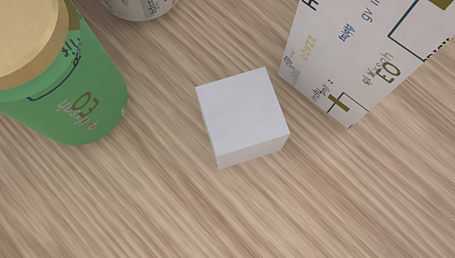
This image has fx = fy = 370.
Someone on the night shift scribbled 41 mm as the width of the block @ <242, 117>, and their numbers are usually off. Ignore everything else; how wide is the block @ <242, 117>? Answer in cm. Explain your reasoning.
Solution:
Depth: about 21.8 cm
Opposite edges: (206, 128), (279, 105)
Size in pixels = sqrt((279 - 206)^2 + (128 - 105)^2) = 77 px
Real size = depth * size in pixels / focal length = 21.8 * 77 / 370 = 4.5 cm
